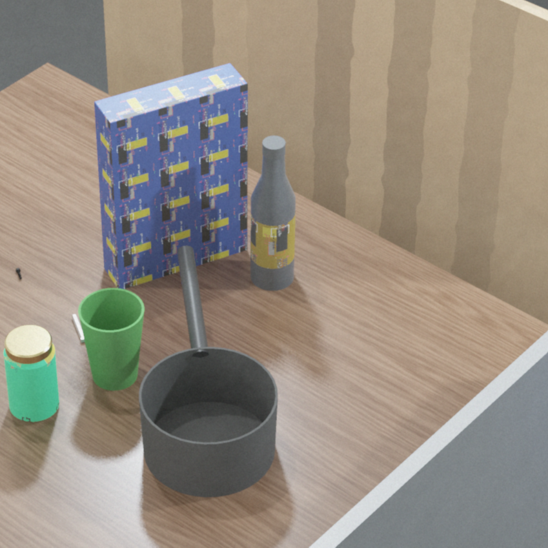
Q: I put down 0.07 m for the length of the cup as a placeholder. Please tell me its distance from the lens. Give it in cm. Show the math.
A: Real size ~ 13.2 cm
Opposite edges: (111, 288), (111, 390)
Size in pixels = 390 - 288 = 102 px
Focal length ~ 1960 px
Depth = focal length * real size / size in pixels = 1960 * 13.2 / 102 = 253.6 cm
